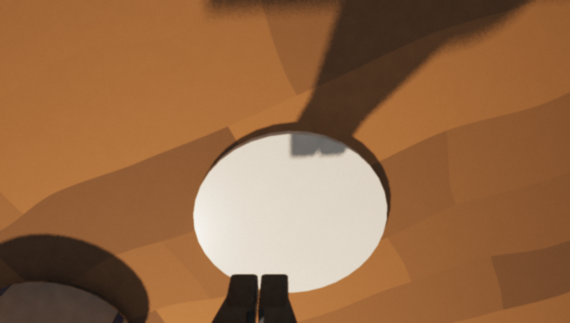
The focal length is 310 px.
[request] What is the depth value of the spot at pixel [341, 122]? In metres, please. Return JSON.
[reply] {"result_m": 0.138}
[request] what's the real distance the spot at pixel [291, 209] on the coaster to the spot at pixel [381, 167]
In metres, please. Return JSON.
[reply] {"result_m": 0.048}
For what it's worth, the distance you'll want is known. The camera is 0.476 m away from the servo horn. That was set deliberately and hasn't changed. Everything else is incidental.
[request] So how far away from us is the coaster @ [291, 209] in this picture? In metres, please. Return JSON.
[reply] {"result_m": 0.152}
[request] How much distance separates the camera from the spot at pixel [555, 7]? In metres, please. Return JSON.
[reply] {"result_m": 0.12}
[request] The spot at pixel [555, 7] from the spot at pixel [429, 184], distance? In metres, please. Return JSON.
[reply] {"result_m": 0.085}
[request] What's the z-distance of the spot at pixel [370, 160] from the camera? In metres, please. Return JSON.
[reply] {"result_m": 0.147}
